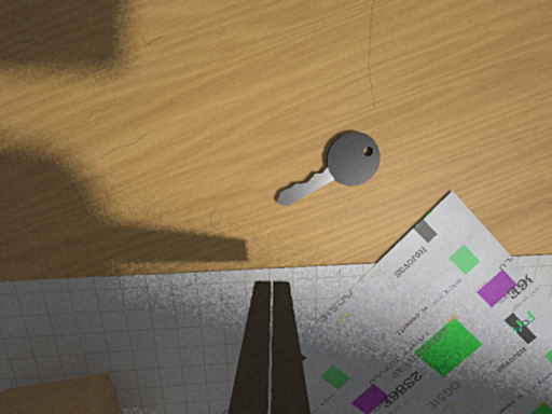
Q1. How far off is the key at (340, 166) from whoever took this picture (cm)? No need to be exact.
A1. 11

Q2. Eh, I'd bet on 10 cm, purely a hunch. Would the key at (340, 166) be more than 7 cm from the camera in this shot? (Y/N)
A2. Y

